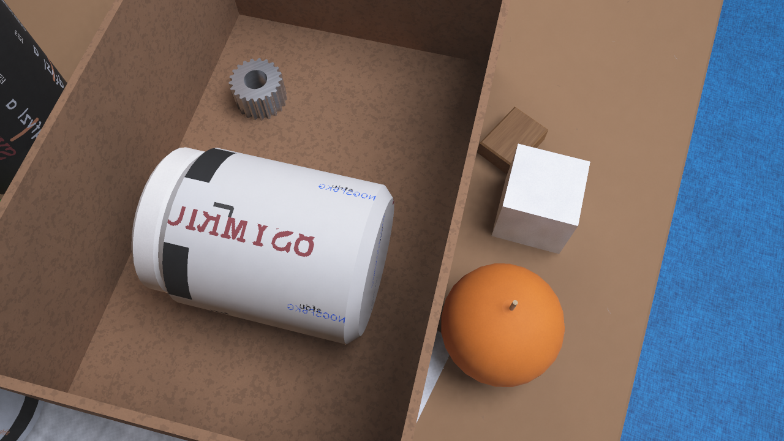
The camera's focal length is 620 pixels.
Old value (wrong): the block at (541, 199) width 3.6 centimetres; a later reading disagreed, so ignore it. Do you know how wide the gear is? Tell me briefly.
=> Around 3.4 centimetres across.
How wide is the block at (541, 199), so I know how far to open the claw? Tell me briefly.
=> About 4.6 centimetres across.
